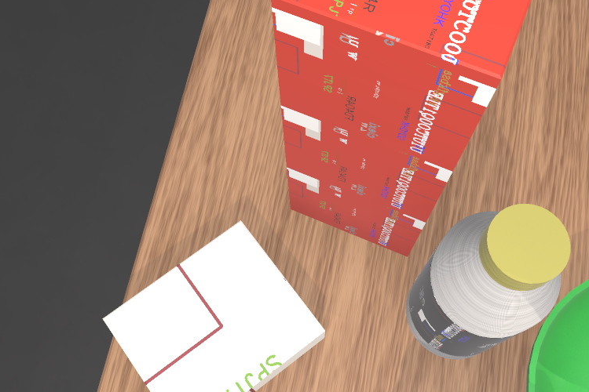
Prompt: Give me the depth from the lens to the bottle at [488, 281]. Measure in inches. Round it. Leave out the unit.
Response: 10

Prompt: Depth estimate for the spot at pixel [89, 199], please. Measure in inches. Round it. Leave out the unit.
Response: 42

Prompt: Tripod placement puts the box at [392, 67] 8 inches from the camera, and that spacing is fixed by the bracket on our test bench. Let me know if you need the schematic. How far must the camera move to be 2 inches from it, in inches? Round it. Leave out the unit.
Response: 6

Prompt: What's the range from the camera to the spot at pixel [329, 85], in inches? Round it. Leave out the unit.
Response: 9

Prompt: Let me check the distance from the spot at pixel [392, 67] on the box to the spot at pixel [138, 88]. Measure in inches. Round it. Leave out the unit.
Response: 37

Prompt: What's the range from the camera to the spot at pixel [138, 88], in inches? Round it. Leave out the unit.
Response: 43

